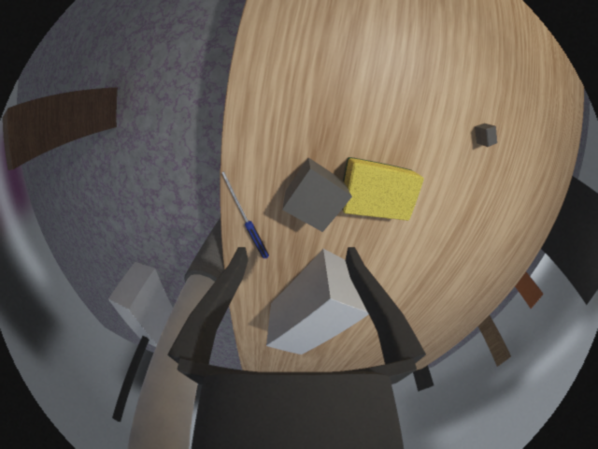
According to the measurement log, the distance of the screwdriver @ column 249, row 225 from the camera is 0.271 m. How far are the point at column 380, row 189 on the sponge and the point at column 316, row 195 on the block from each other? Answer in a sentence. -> Measured in 3D, the distance from the point at column 380, row 189 on the sponge to the point at column 316, row 195 on the block is 0.082 m.
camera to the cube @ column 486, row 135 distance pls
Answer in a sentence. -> Relative to the camera, the cube @ column 486, row 135 sits at a depth of 0.171 m.
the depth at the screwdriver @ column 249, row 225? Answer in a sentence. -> The screwdriver @ column 249, row 225 sits 0.271 m from the camera.
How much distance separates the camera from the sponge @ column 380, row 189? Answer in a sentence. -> Seen from the camera, the sponge @ column 380, row 189 lies at a depth of 0.218 m.
